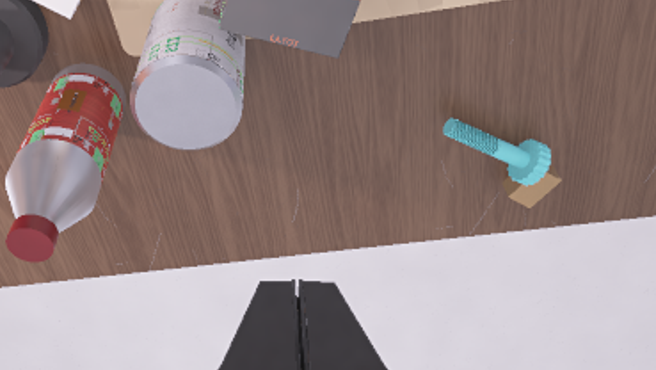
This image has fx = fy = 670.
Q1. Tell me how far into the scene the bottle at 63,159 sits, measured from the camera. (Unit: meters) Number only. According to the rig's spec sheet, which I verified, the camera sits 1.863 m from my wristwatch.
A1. 0.425

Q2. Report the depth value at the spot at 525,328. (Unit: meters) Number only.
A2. 2.242

